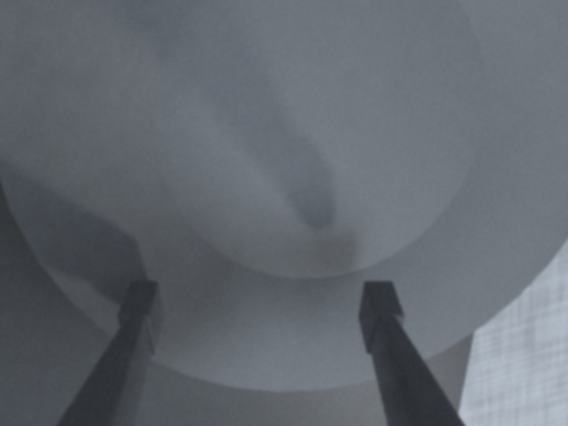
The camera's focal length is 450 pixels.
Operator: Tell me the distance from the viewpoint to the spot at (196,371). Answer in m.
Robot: 0.16
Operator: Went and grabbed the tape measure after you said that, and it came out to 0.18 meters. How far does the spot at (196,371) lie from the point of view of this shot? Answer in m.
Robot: 0.18
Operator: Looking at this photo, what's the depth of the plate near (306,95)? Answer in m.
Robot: 0.16
